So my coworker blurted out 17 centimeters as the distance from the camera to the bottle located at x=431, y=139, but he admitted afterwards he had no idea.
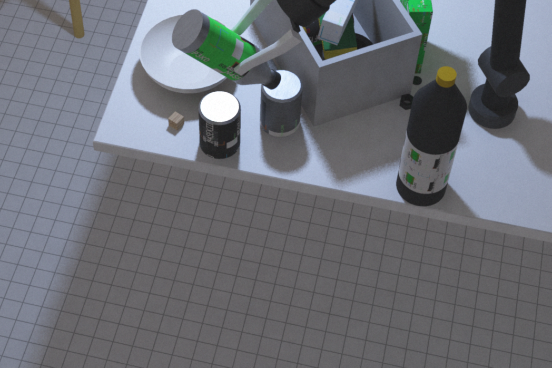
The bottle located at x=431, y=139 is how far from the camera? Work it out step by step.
Real size ≈ 8.5 cm
Endpoints: (407, 130), (458, 141)
Apparent size = √((458 − 407)² + (141 − 130)²) = 52 px
Focal length ≈ 1190 px
Distance from the camera = focal length × real size / apparent size = 1190 × 8.5 / 52 = 194.5 cm
